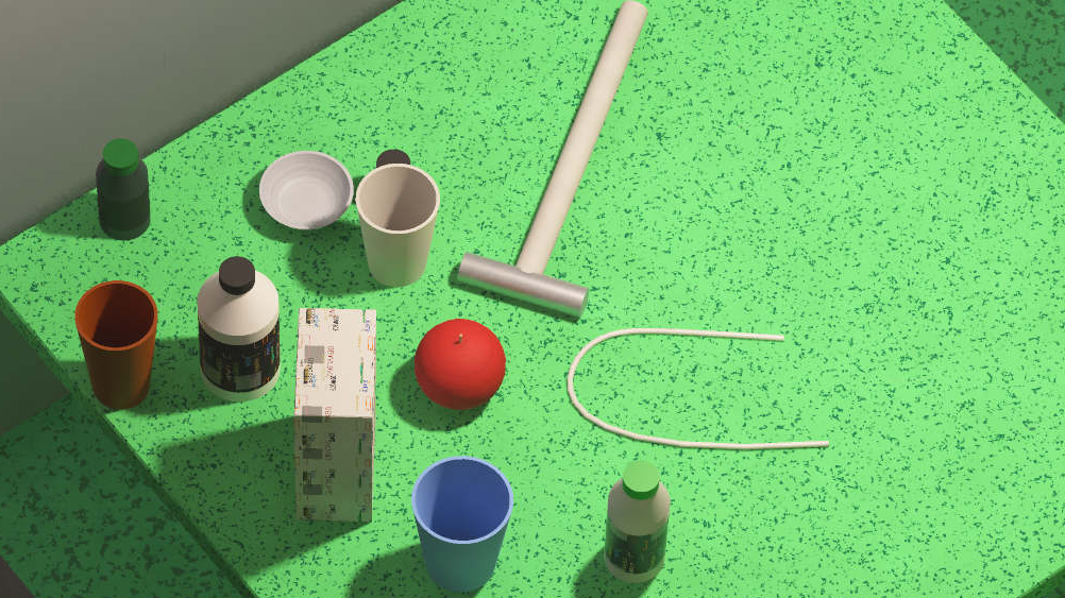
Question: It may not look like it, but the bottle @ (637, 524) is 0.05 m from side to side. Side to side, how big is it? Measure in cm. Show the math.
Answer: Physical span = 5.0 cm, as given
No estimate is needed, so the answer is 5.0 cm.
